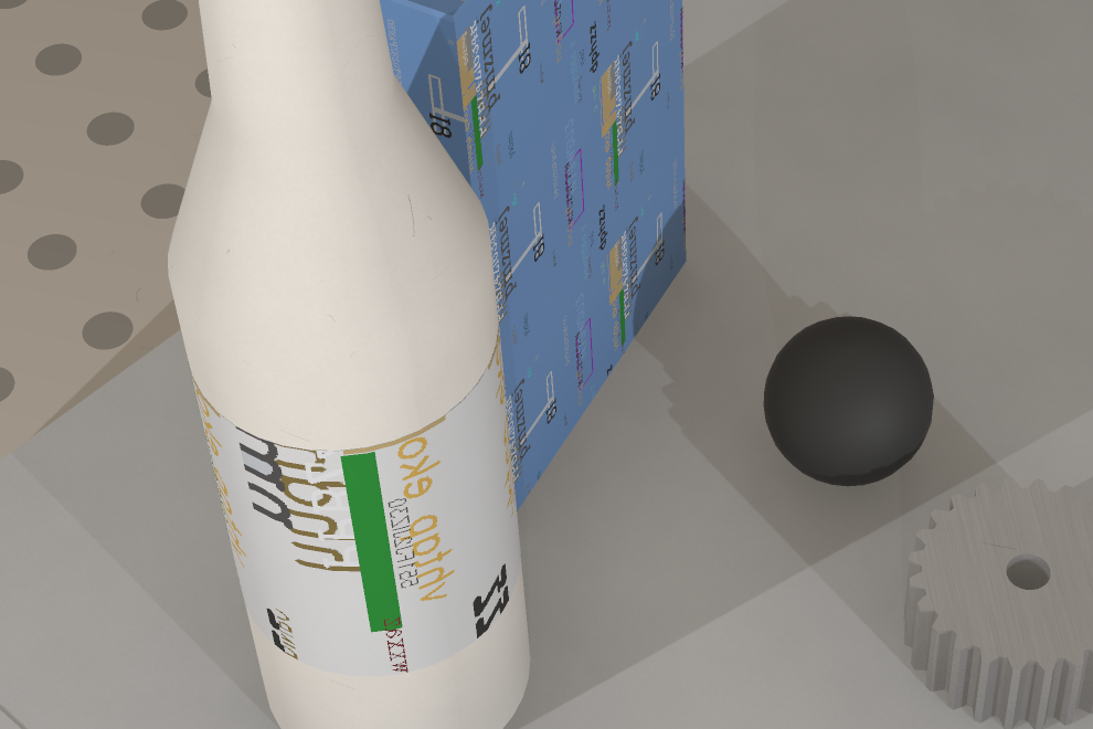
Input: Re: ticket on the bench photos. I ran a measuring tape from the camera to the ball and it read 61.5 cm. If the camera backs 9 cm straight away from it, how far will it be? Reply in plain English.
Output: That comes to 70.5 cm.
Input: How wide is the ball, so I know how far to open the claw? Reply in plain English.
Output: The span of the ball from edge to edge is 3.9 cm.
